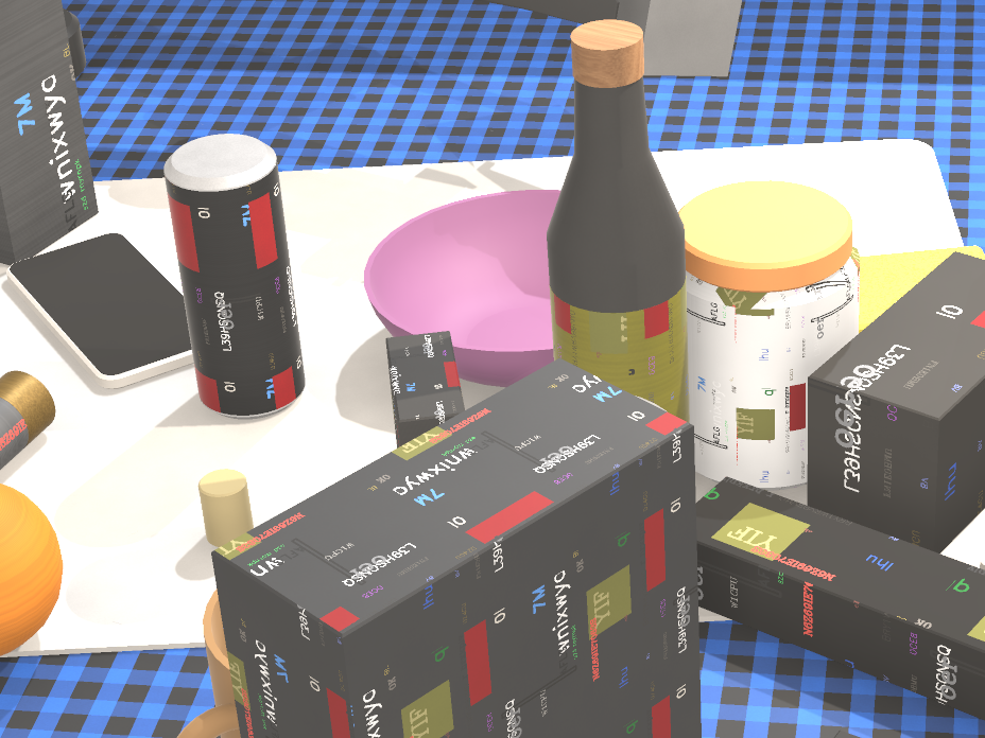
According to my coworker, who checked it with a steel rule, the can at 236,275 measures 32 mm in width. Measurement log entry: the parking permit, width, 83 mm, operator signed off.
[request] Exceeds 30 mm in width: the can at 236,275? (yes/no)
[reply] yes
